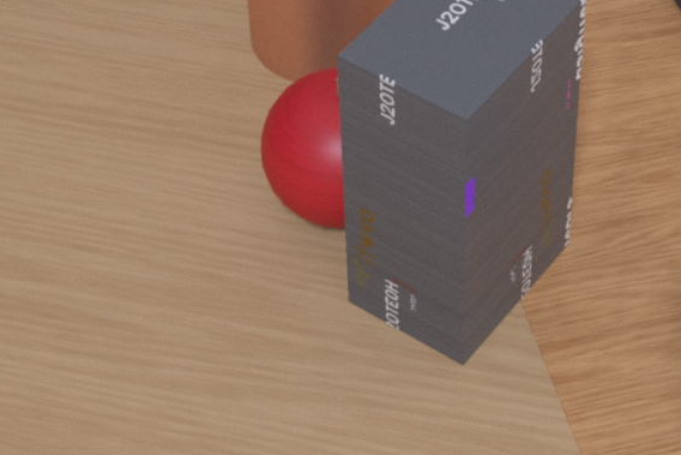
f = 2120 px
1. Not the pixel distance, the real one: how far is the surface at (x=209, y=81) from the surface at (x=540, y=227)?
22.2 cm
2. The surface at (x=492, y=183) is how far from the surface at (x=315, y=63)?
21.2 cm
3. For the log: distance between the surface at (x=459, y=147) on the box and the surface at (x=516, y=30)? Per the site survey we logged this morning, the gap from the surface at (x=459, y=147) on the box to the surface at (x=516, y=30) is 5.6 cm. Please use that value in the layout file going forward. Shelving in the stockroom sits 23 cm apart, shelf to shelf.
5.6 cm
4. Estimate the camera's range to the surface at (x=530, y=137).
88.8 cm
